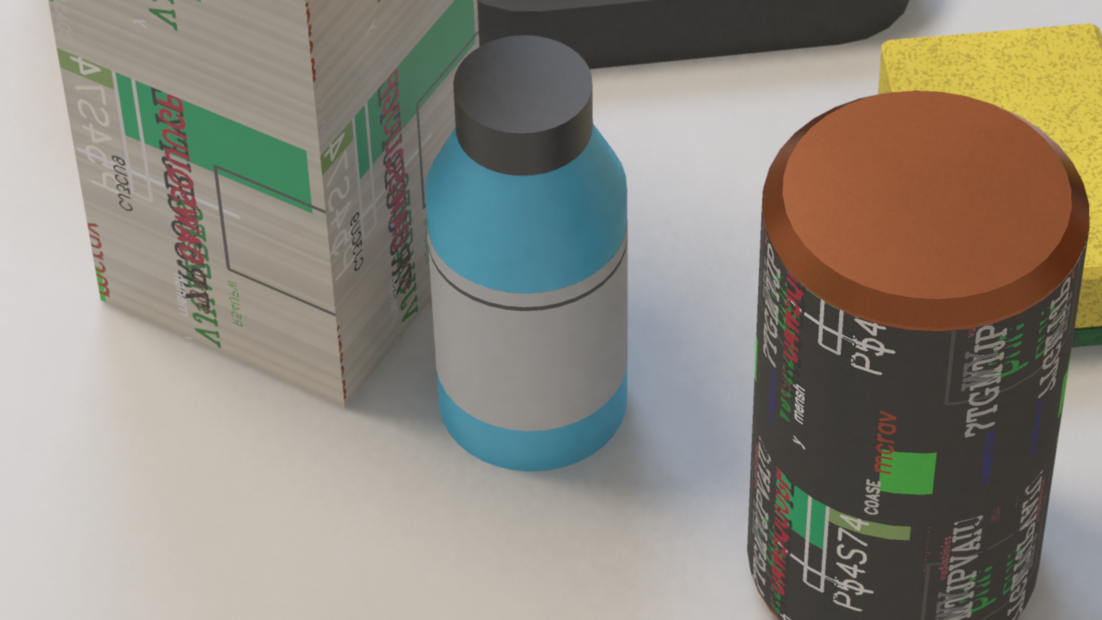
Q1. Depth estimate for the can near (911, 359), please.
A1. I'd estimate 0.67 m.

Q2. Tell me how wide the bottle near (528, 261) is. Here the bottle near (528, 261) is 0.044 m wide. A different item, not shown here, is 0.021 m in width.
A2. Using the given value, 0.044 m.

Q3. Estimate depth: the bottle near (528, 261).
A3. 0.737 m from the camera.

